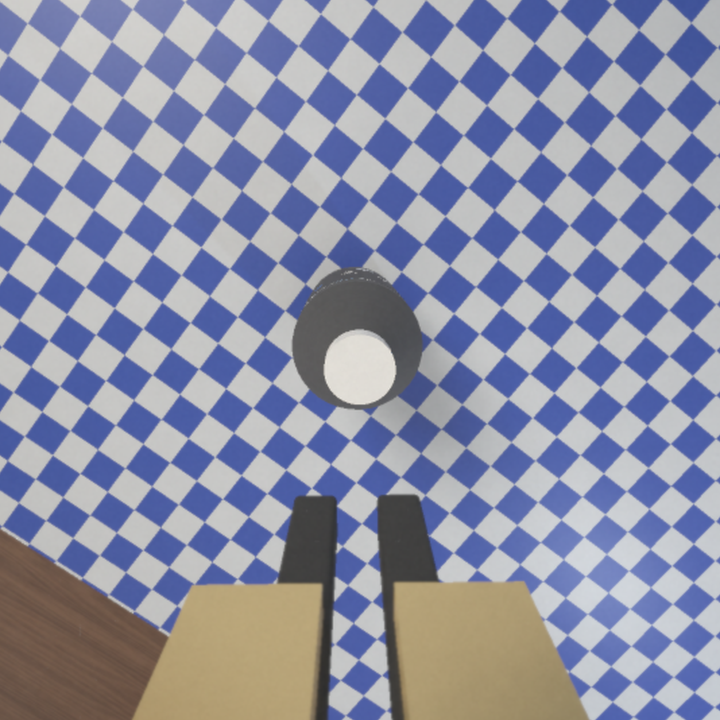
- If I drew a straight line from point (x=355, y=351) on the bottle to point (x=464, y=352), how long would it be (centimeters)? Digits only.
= 18.8
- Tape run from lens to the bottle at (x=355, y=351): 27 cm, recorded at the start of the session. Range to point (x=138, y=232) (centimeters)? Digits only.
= 43.2
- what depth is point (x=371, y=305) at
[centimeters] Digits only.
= 30.4
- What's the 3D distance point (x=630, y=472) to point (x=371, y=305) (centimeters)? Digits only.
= 29.9
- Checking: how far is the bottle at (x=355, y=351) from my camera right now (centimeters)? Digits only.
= 27
